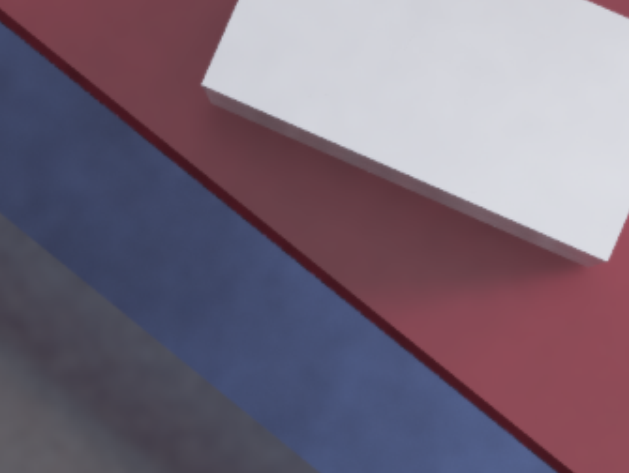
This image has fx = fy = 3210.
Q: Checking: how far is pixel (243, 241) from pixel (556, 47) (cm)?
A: 75.8 cm.
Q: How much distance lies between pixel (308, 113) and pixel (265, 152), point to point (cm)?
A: 5.1 cm.
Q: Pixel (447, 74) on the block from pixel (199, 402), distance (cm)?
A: 54.3 cm.
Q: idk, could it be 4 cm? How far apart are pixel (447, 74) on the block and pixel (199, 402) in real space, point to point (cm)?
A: 54.3 cm.
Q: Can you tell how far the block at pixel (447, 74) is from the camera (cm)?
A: 63.7 cm.
